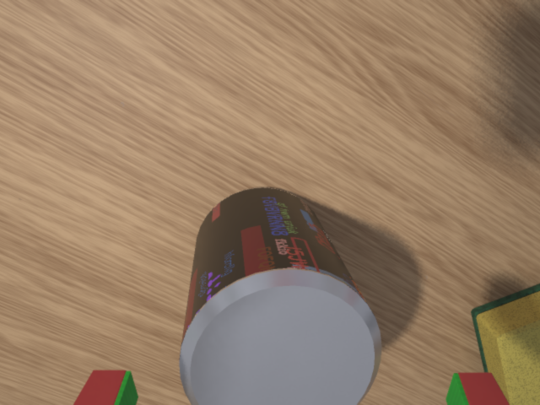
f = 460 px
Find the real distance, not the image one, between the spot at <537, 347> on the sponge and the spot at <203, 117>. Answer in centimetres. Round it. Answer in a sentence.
The direct distance between the spot at <537, 347> on the sponge and the spot at <203, 117> works out to 24 cm.
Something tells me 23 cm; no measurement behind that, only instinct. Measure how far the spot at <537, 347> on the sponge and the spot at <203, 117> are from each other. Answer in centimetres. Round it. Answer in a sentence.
A straight line from the spot at <537, 347> on the sponge to the spot at <203, 117> would be 24 cm long.
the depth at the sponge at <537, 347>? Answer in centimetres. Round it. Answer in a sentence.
Seen from the camera, the sponge at <537, 347> lies at a depth of 27 cm.
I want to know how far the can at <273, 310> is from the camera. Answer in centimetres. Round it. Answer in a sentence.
The camera depth at the can at <273, 310> is 15 cm.
